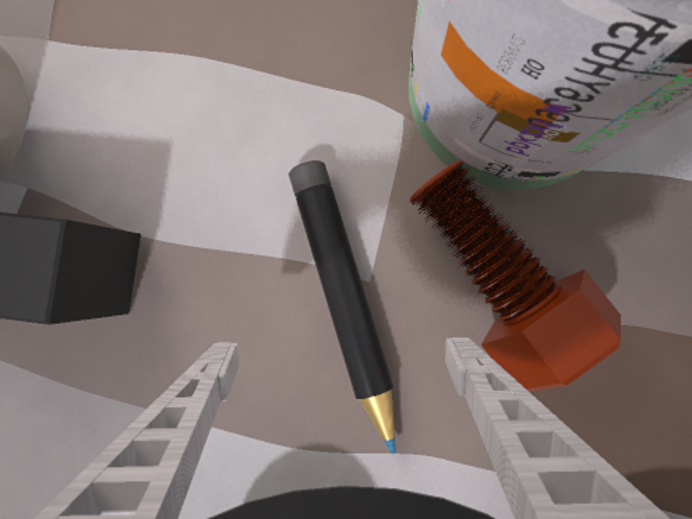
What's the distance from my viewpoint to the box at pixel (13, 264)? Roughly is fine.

Maybe 13 centimeters.

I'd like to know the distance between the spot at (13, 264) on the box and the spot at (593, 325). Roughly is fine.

That's roughly 15 centimeters.

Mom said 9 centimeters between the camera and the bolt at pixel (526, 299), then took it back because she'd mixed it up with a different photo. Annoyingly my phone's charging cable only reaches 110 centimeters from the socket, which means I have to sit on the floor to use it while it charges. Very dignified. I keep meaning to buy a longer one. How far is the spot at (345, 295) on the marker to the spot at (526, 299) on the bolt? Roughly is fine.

Roughly 5 centimeters in a straight line.

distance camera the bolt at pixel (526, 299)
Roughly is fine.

Looks like 14 centimeters.

